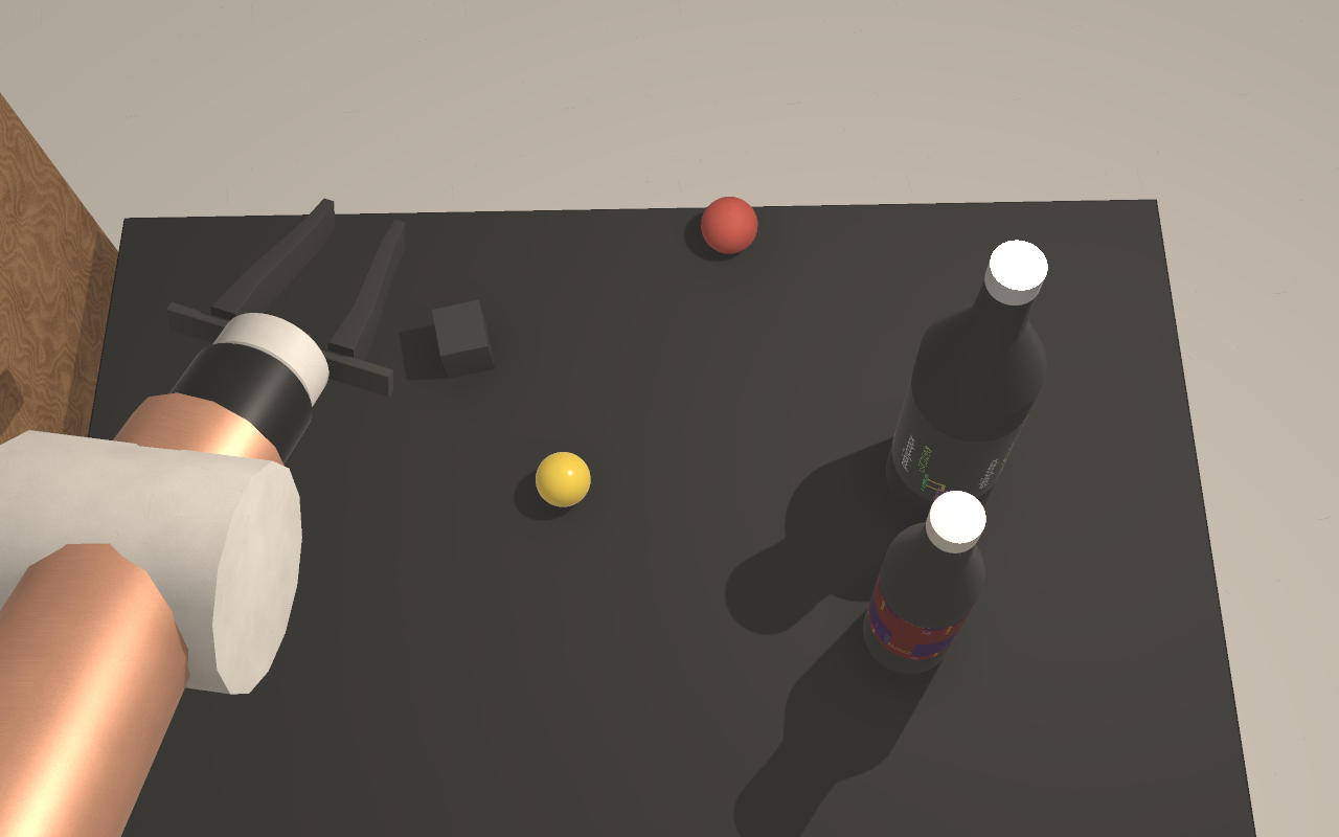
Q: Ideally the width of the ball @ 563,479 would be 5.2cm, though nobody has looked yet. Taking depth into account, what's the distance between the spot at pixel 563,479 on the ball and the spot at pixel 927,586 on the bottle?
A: It comes to 28.4cm.
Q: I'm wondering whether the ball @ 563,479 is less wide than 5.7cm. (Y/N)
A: Y.
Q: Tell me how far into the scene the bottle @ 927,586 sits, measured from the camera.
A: Its depth is about 84.9cm.
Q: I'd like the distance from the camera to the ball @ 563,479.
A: Its depth is about 101.8cm.
